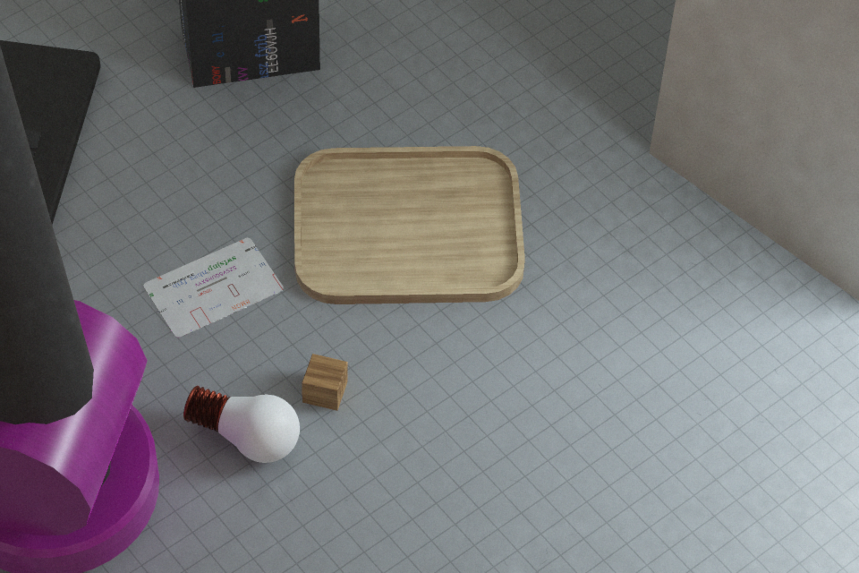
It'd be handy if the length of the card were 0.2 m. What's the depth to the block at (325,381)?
1.48 m
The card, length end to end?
0.09 m
